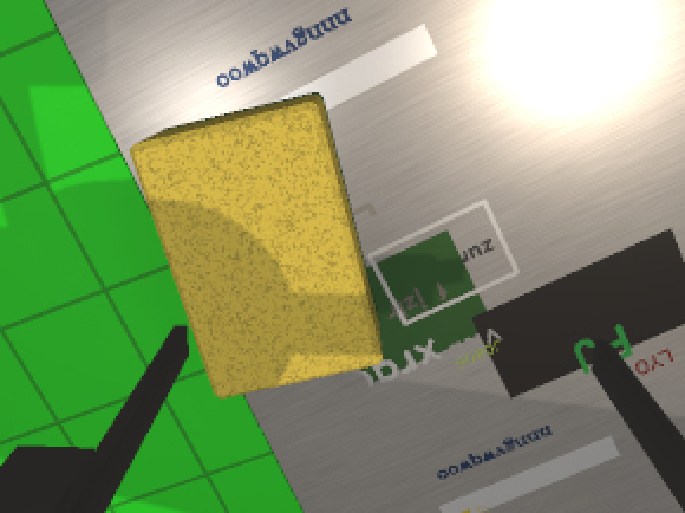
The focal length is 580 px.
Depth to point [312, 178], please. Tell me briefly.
Point [312, 178] sits 0.177 metres from the camera.
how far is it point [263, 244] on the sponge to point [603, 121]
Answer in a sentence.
Going straight from point [263, 244] on the sponge to point [603, 121] covers 0.127 metres.
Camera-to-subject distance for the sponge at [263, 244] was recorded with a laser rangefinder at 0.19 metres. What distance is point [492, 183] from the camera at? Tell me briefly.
Point [492, 183] has a depth from the camera of 0.215 metres.
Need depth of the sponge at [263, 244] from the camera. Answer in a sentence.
Along the camera's viewing axis, the sponge at [263, 244] is 0.19 metres out.
